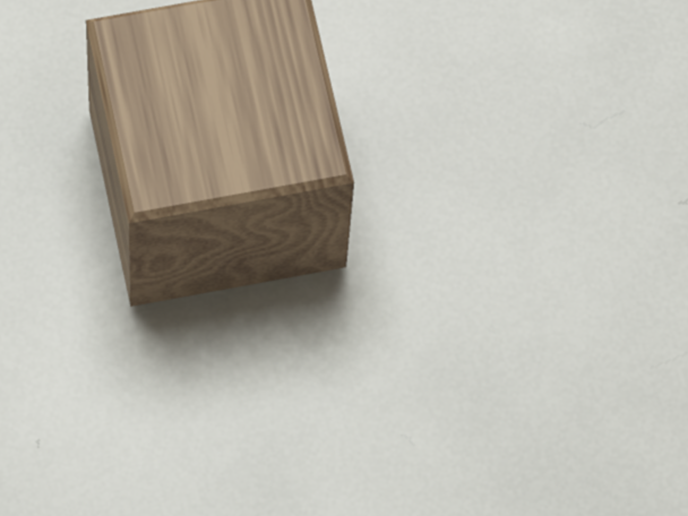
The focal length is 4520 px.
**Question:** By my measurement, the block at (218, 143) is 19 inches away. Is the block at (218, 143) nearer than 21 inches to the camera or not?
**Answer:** yes

